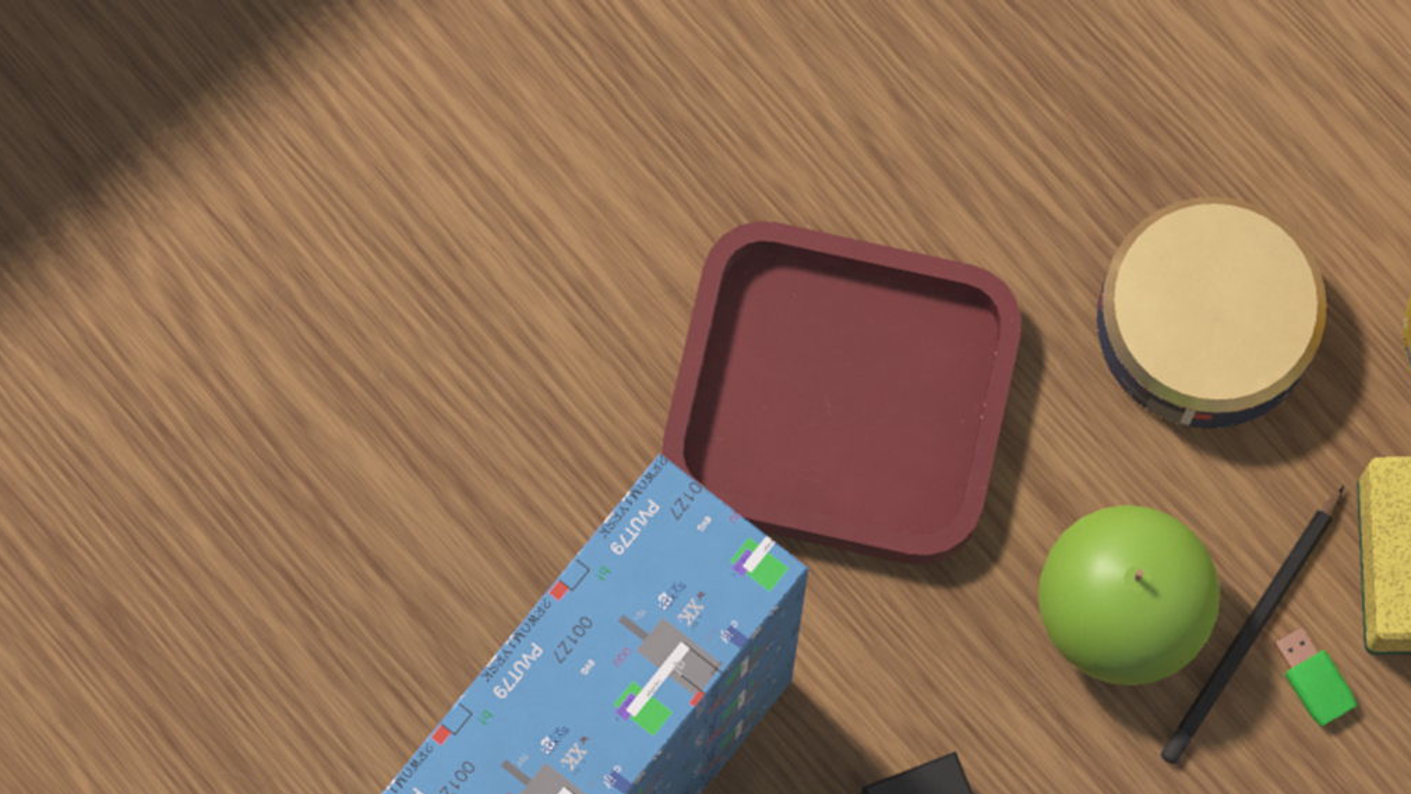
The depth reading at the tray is 1.77 meters.
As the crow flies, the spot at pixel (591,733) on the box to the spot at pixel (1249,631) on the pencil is 0.33 meters.
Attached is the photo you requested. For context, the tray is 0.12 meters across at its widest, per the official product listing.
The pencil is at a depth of 1.68 meters.
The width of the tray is 0.12 meters.
